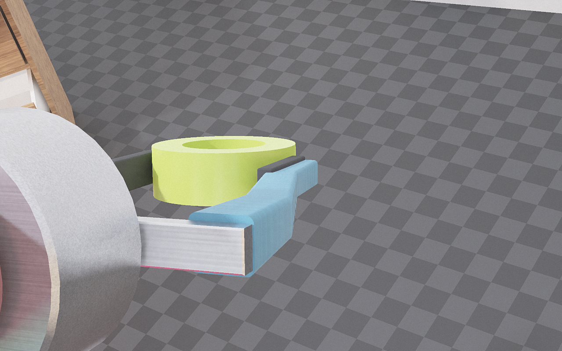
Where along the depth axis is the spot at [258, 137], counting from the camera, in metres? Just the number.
0.364
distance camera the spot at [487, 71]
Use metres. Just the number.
2.012
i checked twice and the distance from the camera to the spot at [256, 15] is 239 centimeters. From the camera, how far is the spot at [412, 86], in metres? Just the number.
2.025
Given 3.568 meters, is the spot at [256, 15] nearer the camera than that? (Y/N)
Y
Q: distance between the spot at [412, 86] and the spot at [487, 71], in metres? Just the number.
0.167
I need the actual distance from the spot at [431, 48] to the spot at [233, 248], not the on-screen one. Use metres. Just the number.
1.962
